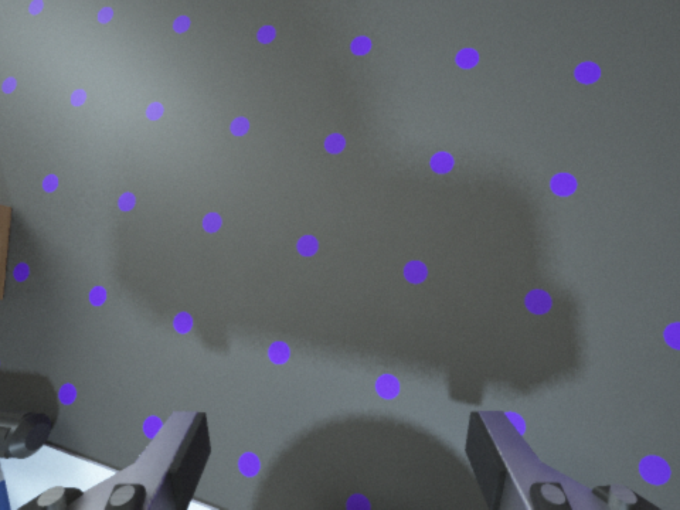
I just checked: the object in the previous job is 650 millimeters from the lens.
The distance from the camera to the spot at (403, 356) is 125 millimeters.
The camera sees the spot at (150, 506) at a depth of 77 millimeters.
